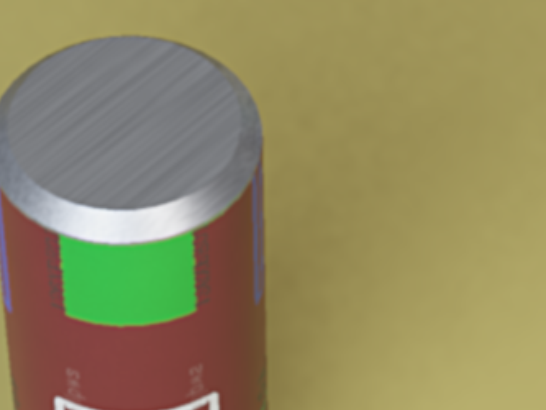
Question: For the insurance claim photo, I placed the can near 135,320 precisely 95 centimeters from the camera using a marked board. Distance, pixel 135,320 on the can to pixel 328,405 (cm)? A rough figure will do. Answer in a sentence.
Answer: It comes to 16 centimeters.

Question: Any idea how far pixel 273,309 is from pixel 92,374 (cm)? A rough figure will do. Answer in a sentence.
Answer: I get 16 centimeters.

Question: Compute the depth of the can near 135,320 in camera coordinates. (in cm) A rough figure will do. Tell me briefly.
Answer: Depth: 95 centimeters.

